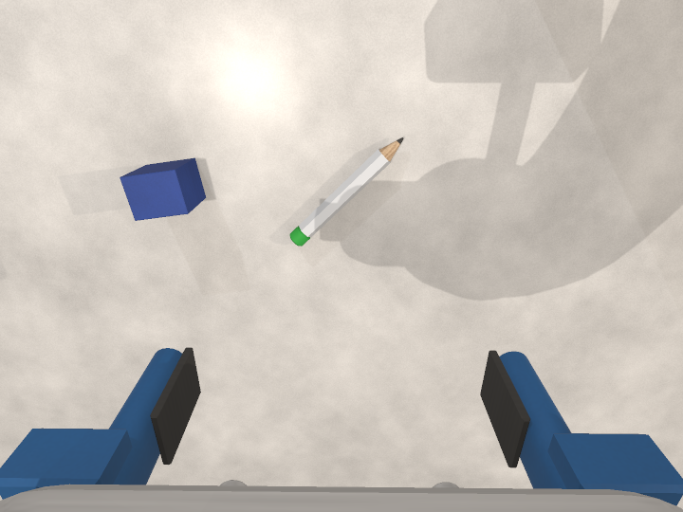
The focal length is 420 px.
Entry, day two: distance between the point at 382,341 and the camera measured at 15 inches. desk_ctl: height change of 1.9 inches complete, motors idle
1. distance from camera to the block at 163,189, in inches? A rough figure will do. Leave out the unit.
11
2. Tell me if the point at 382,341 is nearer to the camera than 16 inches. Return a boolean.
True
